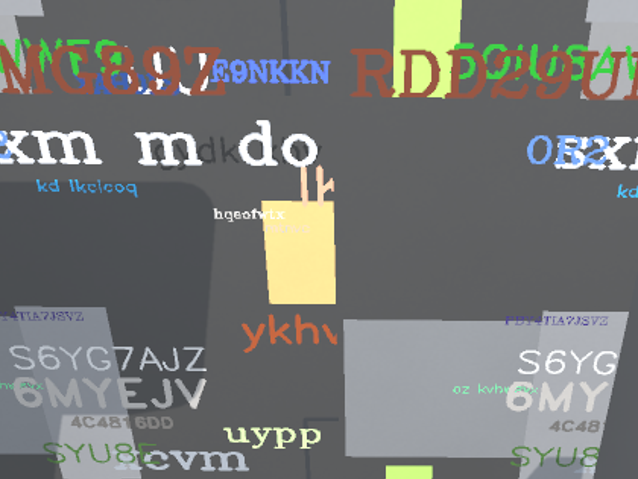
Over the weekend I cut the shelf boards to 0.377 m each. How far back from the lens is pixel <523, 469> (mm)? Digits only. 151
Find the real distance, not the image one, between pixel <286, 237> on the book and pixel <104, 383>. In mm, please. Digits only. 47
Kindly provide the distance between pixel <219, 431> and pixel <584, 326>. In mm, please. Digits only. 71
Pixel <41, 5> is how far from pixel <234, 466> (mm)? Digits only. 90
